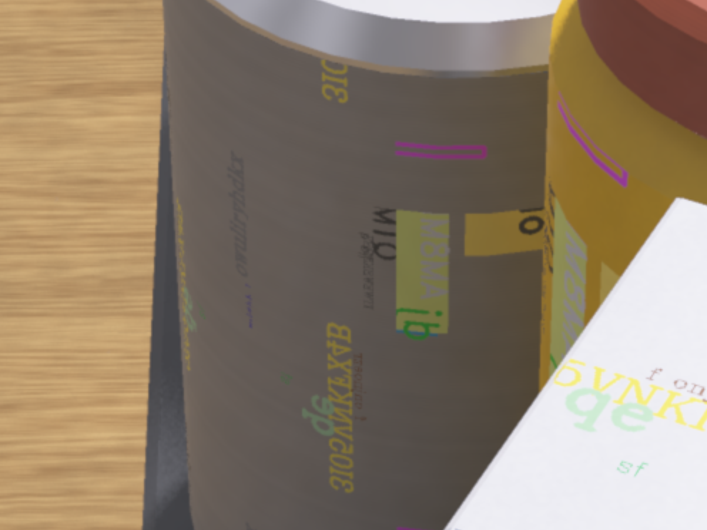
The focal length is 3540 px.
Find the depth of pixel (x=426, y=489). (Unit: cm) Around 45 centimetres.
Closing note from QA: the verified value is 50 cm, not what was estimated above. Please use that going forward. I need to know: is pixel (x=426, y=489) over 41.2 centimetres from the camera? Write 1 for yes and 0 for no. 1
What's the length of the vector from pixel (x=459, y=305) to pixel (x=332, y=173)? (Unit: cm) It comes to 2.6 centimetres.
